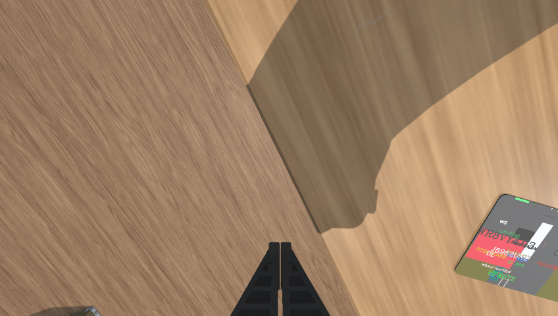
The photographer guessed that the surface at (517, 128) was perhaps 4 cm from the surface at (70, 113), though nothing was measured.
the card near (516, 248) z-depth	16 cm
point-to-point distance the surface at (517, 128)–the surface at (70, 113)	120 cm
